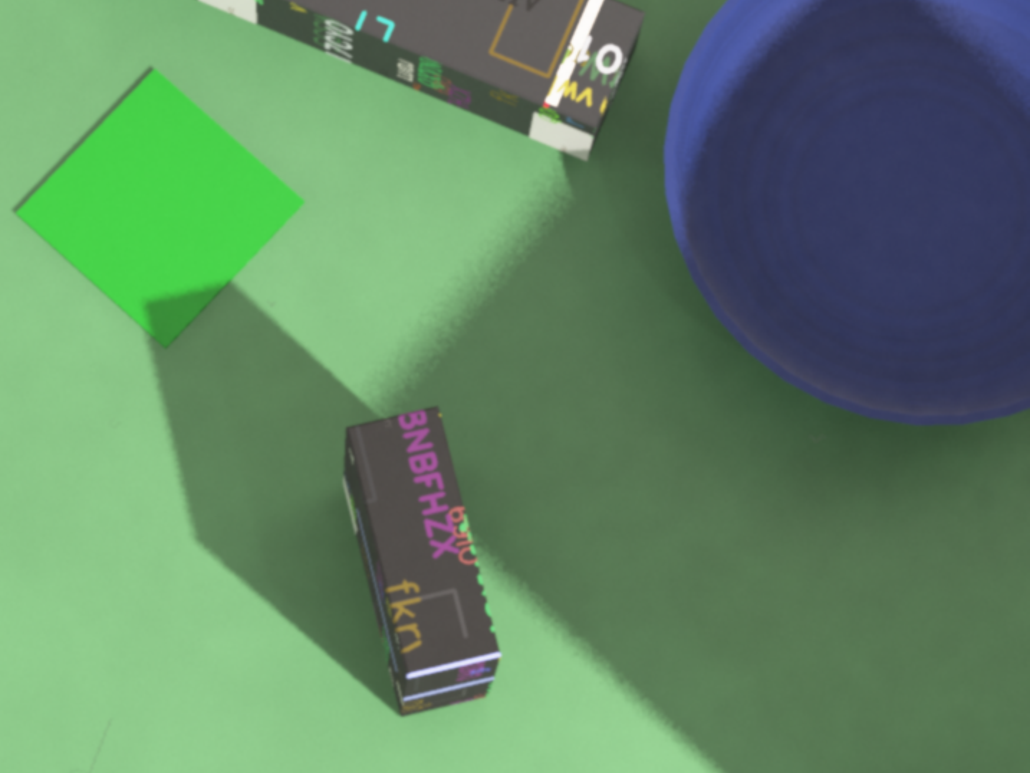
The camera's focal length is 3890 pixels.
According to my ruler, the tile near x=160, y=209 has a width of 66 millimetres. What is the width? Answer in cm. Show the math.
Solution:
True size = 6.6 cm (your figure)
No estimate is needed, so the answer is 6.6 cm.
